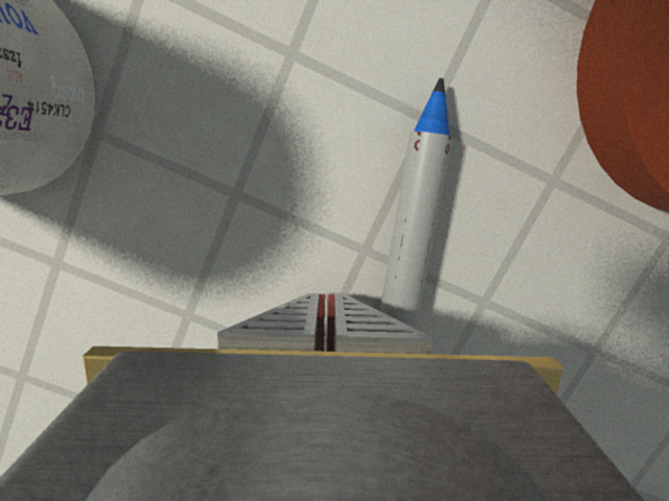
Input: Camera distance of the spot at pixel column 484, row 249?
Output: About 16.5 centimeters.
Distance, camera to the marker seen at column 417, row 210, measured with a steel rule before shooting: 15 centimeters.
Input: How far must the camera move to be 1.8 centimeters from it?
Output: That comes to 13.2 centimeters.
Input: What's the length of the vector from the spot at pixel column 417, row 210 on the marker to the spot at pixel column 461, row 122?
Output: Straight line: 3.8 centimeters.
